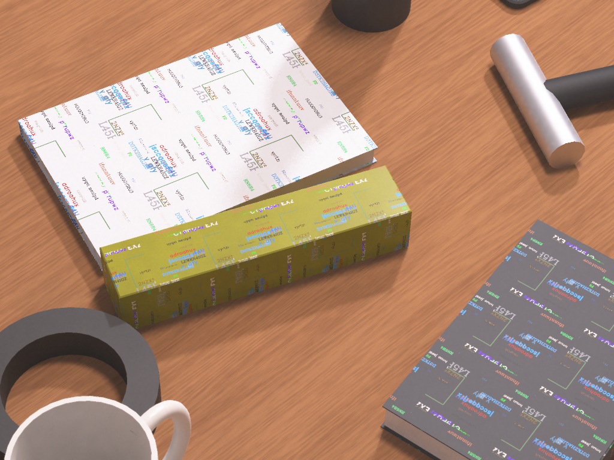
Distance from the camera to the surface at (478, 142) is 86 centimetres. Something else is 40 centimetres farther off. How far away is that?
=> 126 centimetres
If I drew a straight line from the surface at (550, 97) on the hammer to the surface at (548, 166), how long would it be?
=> 3.7 centimetres
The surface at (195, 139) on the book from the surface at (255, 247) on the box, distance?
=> 9.4 centimetres
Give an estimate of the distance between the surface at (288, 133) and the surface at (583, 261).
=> 17.2 centimetres
